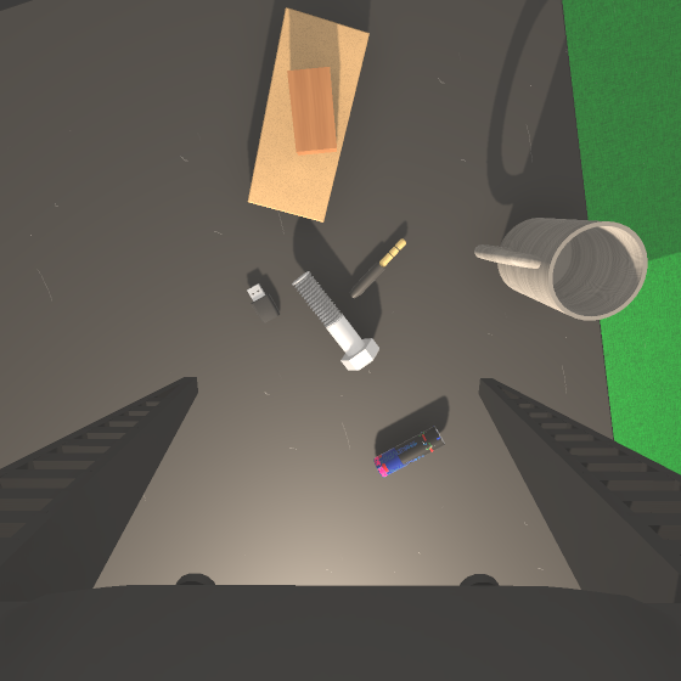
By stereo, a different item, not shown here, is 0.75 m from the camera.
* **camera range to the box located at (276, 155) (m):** 0.36
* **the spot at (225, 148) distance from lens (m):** 0.38
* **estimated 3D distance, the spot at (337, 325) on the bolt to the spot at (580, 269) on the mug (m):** 0.22
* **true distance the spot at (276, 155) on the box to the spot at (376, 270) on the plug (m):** 0.13
